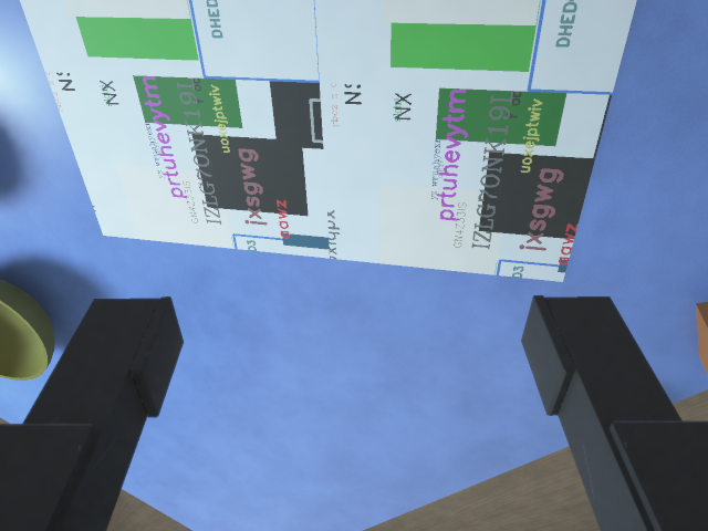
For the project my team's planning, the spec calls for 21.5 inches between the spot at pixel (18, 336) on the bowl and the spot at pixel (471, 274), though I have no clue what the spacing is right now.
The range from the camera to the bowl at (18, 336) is 17.2 inches.
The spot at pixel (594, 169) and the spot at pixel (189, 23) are 8.4 inches apart.
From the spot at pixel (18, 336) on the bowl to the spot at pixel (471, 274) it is 14.6 inches.
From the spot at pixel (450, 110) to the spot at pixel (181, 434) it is 14.9 inches.
